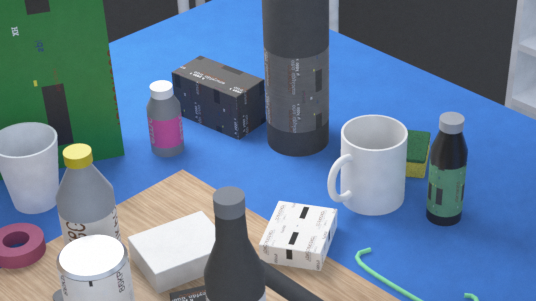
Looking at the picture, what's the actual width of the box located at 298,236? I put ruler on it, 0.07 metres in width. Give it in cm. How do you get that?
True size ~ 7.0 cm, as given
No estimate is needed, so the answer is 7.0 cm.
